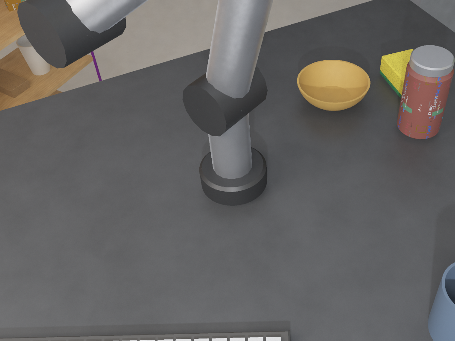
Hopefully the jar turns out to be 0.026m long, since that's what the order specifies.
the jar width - 0.062m
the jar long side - 0.133m
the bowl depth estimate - 0.915m
